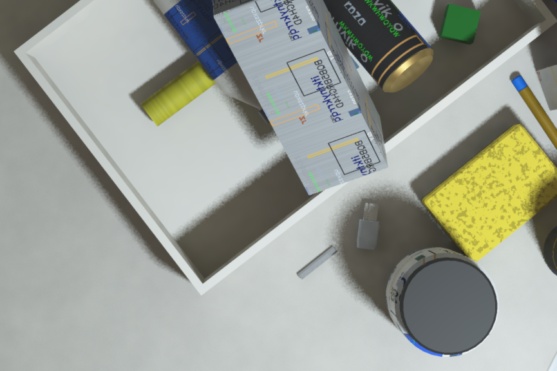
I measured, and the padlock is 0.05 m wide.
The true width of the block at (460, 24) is 0.03 m.
